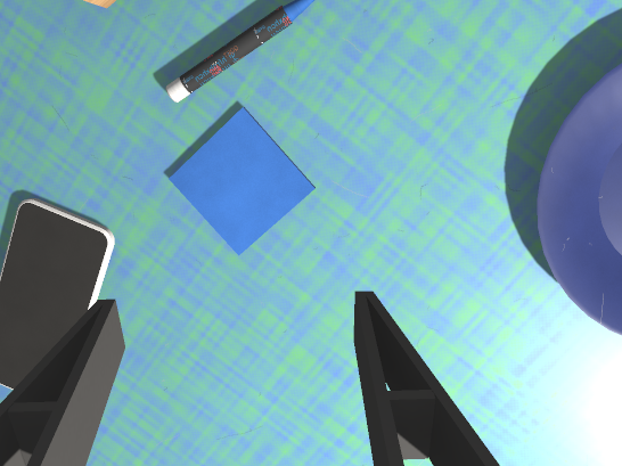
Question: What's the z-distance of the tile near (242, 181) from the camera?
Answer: 37.9 cm

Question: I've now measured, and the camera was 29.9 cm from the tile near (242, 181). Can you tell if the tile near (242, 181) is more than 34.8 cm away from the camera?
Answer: no

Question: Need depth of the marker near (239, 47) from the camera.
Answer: 28 cm

